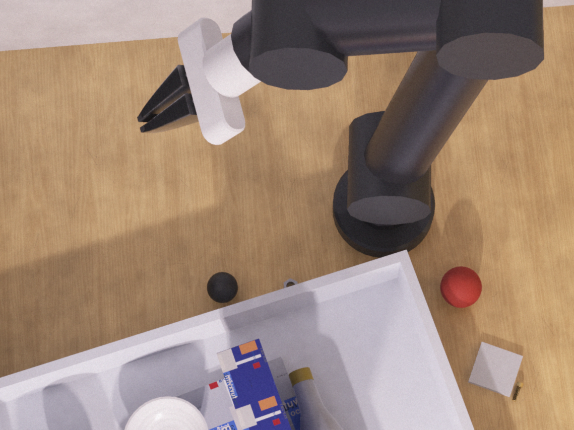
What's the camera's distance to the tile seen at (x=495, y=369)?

Looks like 2.02 m.

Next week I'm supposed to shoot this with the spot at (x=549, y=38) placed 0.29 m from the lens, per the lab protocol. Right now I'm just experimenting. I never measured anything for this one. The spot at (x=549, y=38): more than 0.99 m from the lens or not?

Yes

